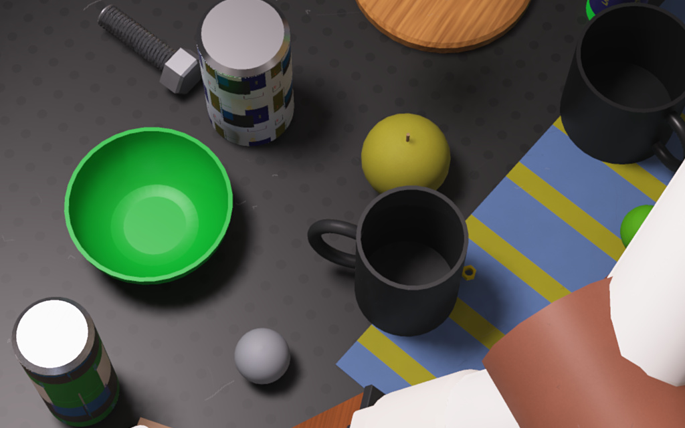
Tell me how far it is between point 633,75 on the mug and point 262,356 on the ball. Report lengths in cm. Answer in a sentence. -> The distance is about 37.2 cm.
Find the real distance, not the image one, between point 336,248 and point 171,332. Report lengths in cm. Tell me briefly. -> Roughly 13.7 cm in a straight line.
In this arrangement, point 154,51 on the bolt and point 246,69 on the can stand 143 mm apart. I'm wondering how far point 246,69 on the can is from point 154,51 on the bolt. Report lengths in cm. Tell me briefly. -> Straight line: 14.3 cm.
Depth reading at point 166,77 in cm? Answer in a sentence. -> The depth is 120.5 cm.
